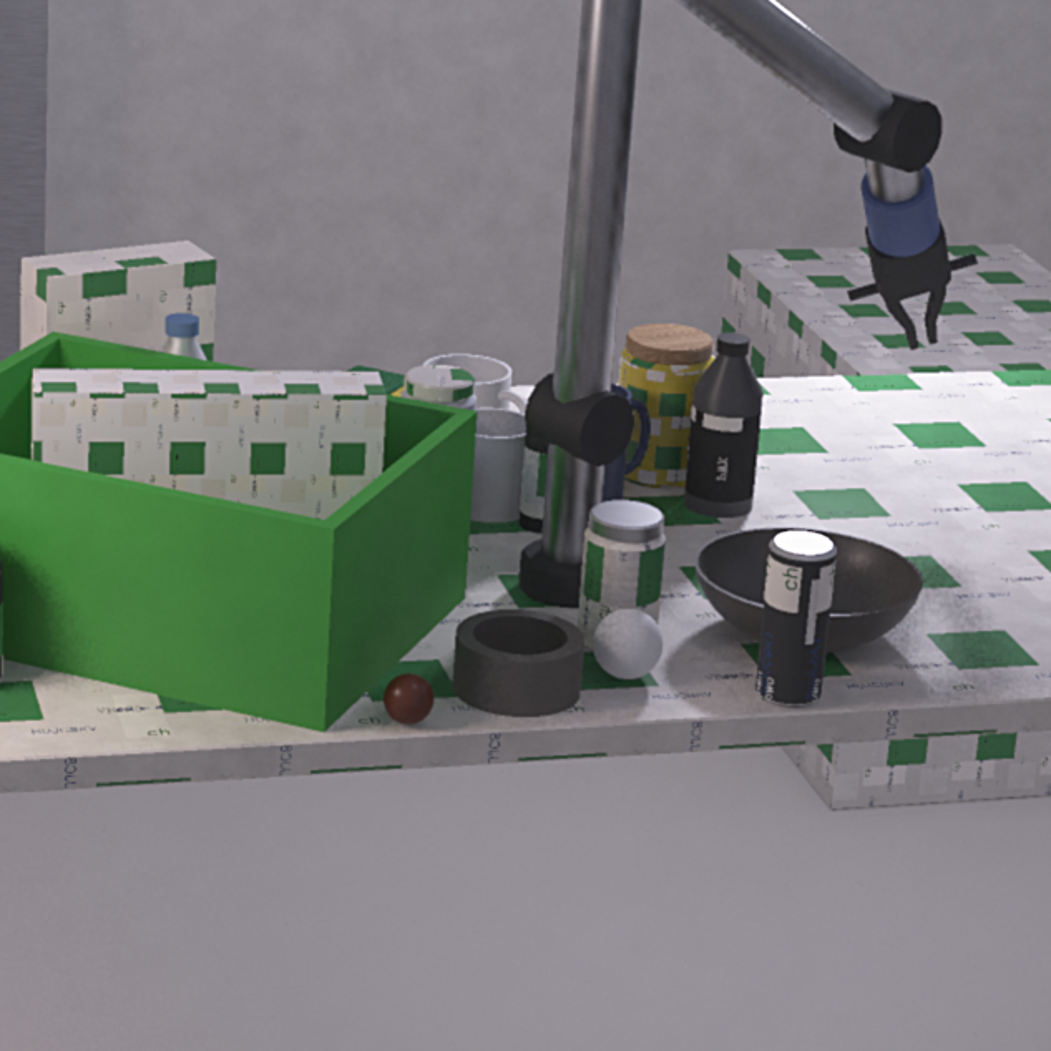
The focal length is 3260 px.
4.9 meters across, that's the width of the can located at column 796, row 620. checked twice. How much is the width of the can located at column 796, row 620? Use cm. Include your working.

4.9 meters can't be right, so I'll go by the picture.
Depth ~ 258.4 cm
Opposite edges: (762, 616), (827, 622)
Apparent span = sqrt((827 - 762)**2 + (622 - 616)**2) = 65 px
Actual span = depth * apparent span / focal length = 258.4 * 65 / 3260 = 5.2 cm
